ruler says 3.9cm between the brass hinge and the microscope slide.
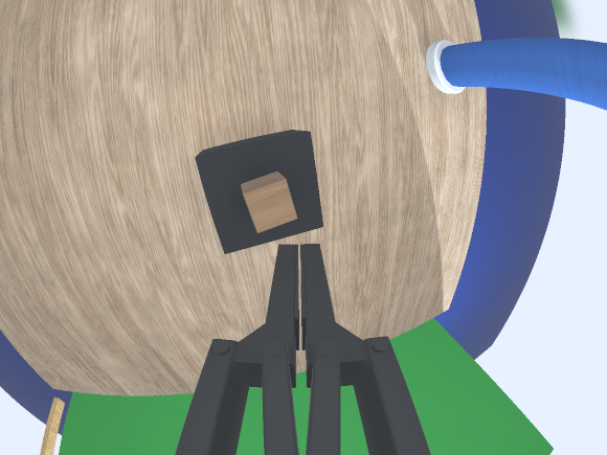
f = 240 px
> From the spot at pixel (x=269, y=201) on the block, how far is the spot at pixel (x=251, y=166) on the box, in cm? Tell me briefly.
Approximately 4.2 cm.
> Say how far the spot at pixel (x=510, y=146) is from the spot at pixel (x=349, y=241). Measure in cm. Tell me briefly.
Somewhere around 215.8 cm.
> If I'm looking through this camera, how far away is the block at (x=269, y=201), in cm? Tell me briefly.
That's 18.2 cm.
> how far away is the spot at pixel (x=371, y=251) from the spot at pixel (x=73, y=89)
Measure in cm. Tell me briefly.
Close to 47.9 cm.
